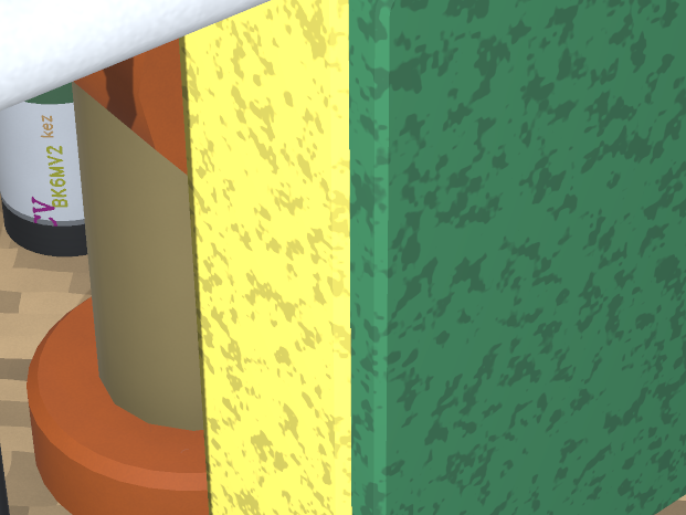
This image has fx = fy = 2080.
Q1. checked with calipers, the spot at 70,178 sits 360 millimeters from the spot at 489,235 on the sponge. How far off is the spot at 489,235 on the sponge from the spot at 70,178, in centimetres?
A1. 36 cm

